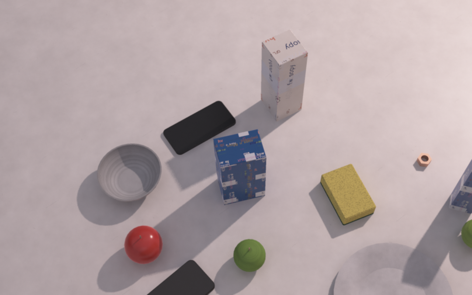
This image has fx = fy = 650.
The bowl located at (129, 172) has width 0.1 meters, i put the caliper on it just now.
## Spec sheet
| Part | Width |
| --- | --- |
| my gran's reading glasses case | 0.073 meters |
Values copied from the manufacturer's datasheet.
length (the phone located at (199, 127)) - 0.11 meters
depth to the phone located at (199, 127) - 1.08 meters
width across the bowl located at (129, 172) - 0.1 meters
